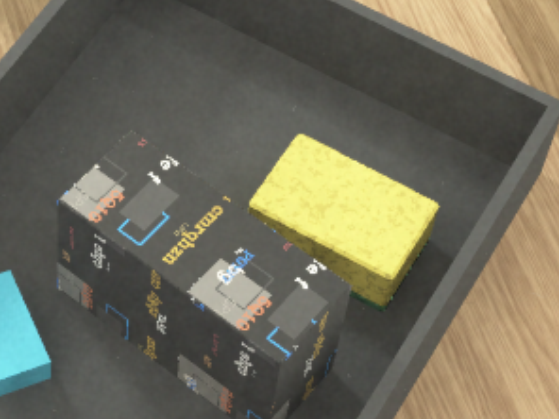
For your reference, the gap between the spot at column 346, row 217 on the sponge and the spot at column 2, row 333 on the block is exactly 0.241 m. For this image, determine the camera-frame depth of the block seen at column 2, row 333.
~1.265 m

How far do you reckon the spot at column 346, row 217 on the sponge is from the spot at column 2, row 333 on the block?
0.241 m

